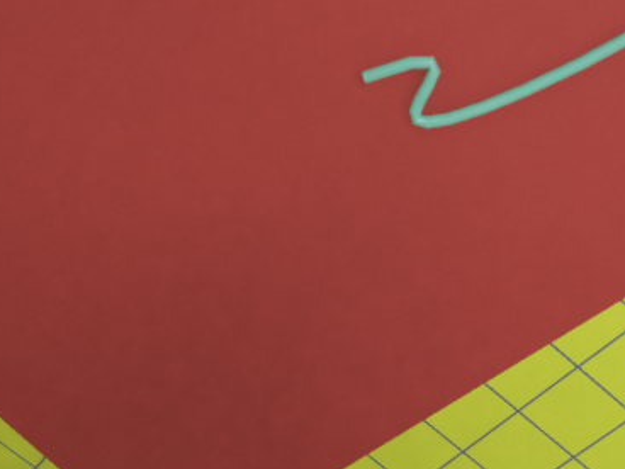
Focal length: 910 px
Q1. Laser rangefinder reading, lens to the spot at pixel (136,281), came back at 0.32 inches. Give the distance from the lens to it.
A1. About 12.3 inches, going by the photo. Is 0.32 inches a typo?

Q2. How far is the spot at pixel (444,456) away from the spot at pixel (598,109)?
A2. 5.4 inches

